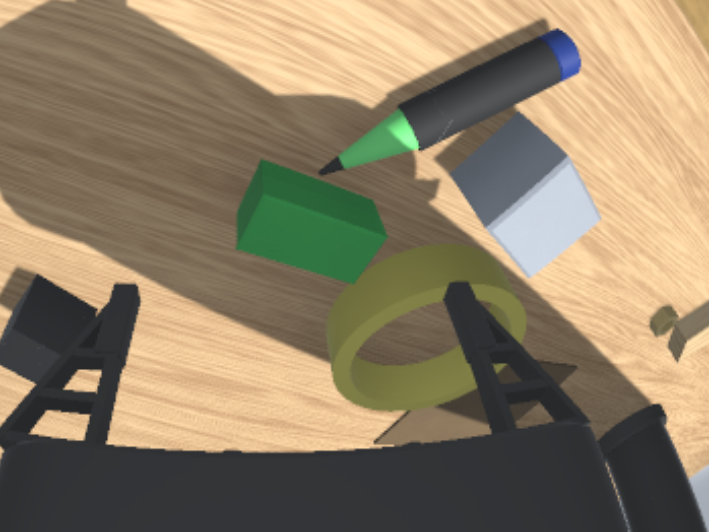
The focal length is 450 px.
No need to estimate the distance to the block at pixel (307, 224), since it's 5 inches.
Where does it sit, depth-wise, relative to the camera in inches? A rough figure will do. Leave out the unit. 5
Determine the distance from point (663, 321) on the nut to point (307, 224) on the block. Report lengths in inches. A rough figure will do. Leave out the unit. 10
